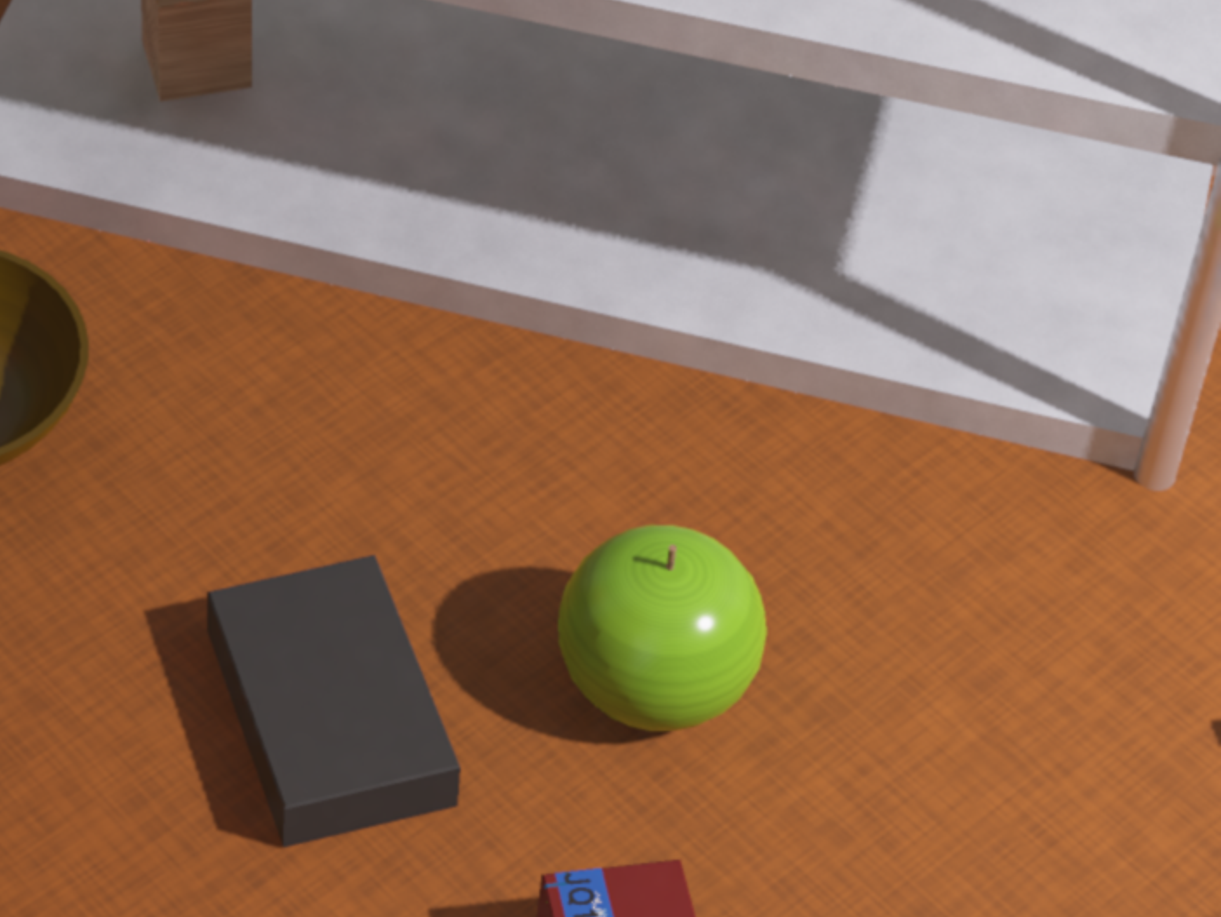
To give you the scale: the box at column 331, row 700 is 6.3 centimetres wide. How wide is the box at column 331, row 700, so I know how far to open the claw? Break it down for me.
True size: about 6.3 cm (given)
So the width is 6.3 cm.
